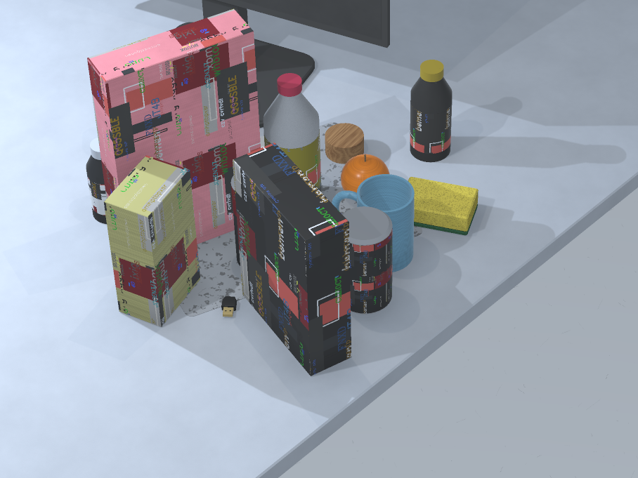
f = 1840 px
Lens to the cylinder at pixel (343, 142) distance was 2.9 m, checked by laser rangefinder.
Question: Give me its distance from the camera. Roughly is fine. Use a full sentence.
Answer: Relative to the camera, the cylinder at pixel (343, 142) sits at a depth of 2.9 m.

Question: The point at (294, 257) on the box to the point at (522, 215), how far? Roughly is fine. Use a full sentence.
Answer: Measured in 3D, the distance from the point at (294, 257) on the box to the point at (522, 215) is 0.5 m.

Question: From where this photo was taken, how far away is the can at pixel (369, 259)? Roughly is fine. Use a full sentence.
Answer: The camera sees the can at pixel (369, 259) at a depth of 2.6 m.

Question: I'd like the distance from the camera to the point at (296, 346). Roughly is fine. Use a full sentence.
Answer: Along the camera's viewing axis, the point at (296, 346) is 2.6 m out.

